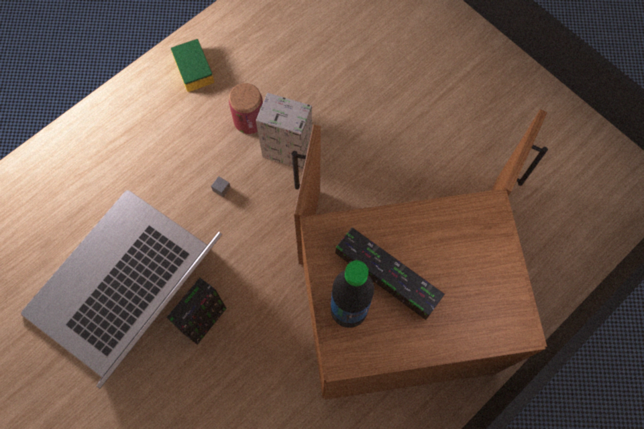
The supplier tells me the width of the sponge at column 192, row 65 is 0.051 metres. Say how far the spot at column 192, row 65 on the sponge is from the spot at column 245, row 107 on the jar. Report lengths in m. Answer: Straight line: 0.165 metres.
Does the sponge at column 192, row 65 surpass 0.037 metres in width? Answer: yep
